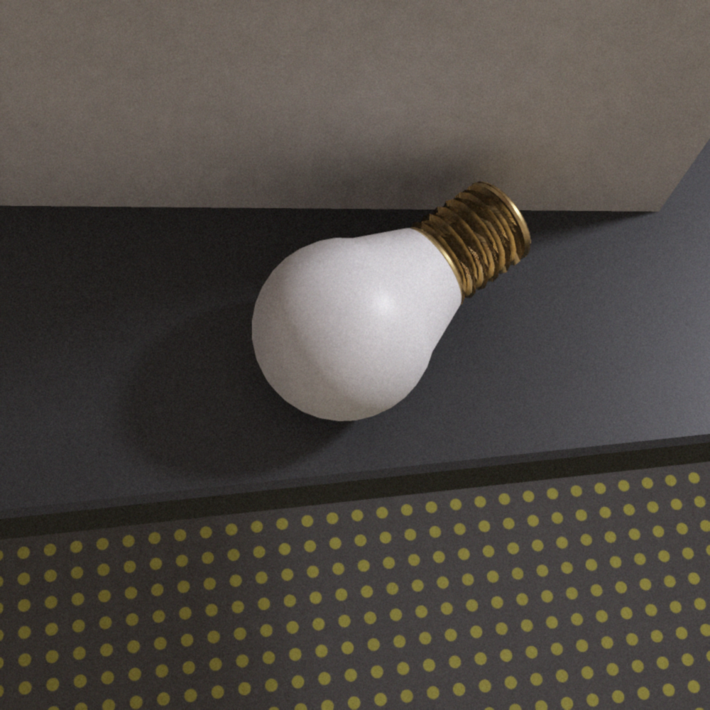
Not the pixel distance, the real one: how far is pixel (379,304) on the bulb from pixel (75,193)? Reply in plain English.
About 10.6 centimetres apart.

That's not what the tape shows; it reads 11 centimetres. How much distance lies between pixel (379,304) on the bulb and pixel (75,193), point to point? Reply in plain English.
No need to estimate: it's 11 centimetres.

